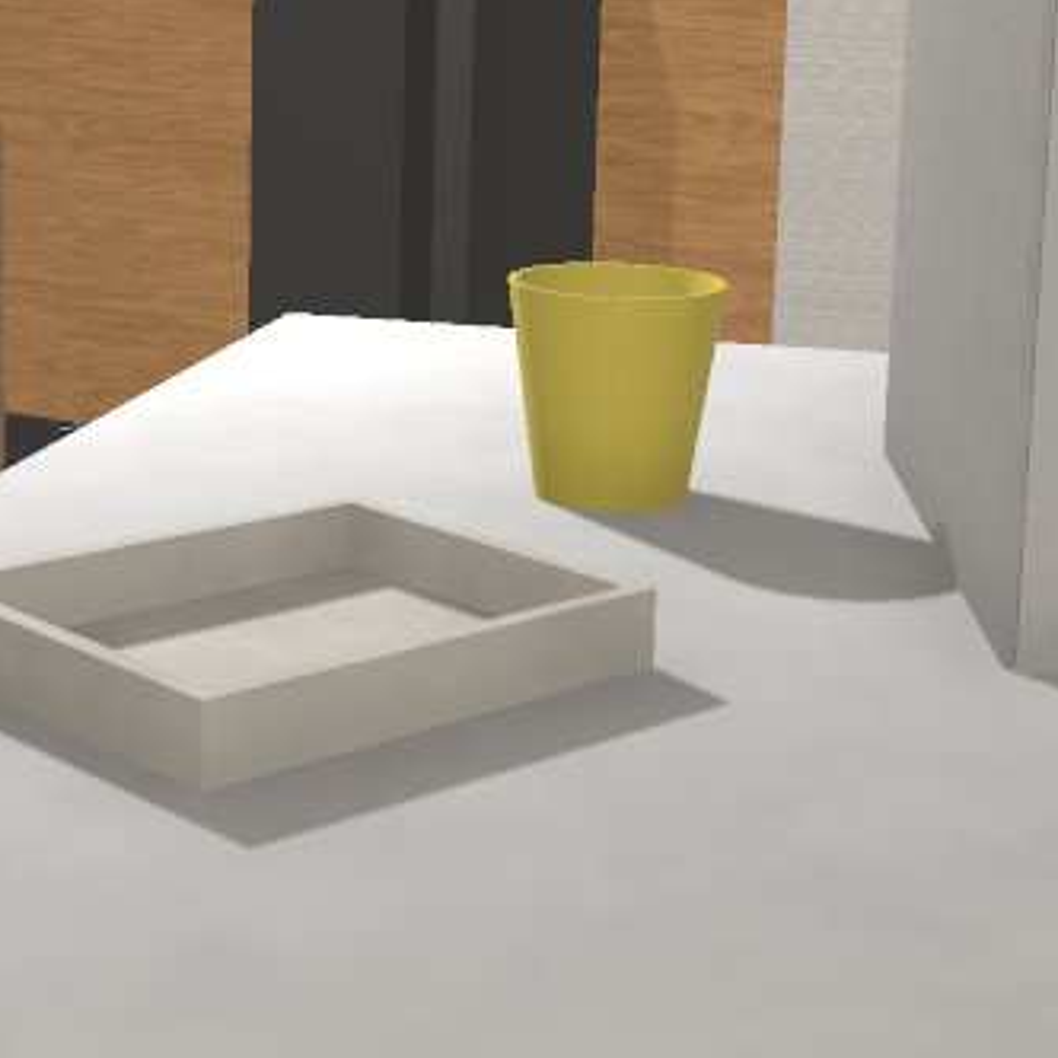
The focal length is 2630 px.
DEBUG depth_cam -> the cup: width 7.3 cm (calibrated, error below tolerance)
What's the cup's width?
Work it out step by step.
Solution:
Actual size = 7.3 cm (as stated)
There's nothing to calculate: the width is 7.3 cm.
